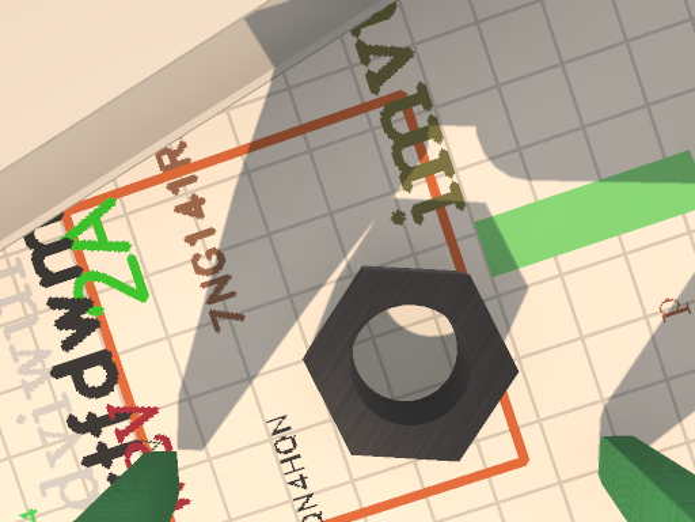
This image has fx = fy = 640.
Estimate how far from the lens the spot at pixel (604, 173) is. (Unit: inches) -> 4.9 in.
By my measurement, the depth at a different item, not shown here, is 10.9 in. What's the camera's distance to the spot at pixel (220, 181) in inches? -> 5 in.
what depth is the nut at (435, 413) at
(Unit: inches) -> 4.4 in.
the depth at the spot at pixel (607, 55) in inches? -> 4.8 in.
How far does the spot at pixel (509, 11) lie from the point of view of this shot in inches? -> 4.9 in.
